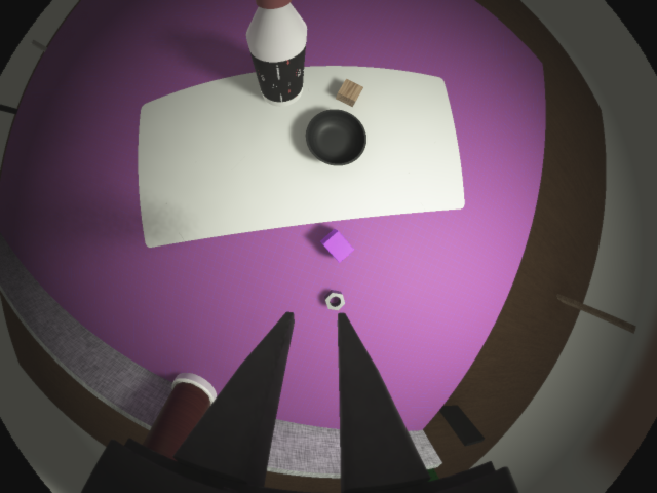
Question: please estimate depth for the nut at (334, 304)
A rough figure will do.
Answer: 33 cm

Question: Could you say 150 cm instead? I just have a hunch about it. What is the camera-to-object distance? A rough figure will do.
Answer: 33 cm

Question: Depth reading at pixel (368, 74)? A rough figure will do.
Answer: 29 cm

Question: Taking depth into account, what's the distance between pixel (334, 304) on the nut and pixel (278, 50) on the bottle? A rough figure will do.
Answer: 32 cm

